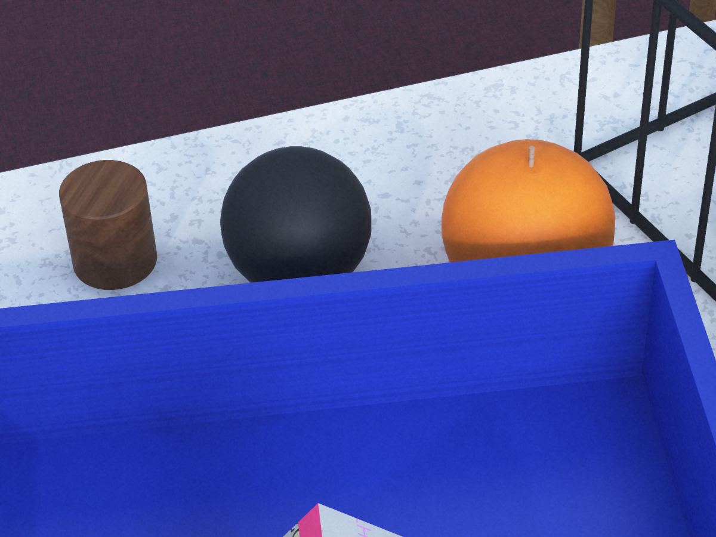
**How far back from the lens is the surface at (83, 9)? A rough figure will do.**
Looks like 86 inches.

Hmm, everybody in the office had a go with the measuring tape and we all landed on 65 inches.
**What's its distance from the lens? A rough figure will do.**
65 inches from the camera.

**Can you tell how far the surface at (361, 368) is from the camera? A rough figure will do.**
The camera is 23 inches from the surface at (361, 368).

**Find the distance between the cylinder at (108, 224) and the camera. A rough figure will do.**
The depth is 24 inches.

